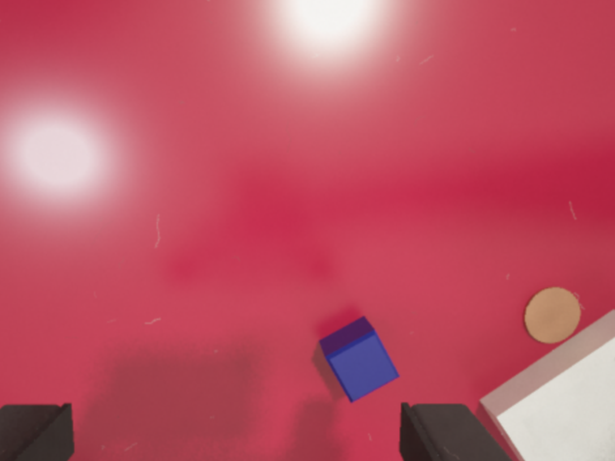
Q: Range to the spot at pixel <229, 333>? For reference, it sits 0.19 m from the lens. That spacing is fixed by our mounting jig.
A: 0.19 m
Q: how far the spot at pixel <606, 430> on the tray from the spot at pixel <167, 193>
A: 0.216 m
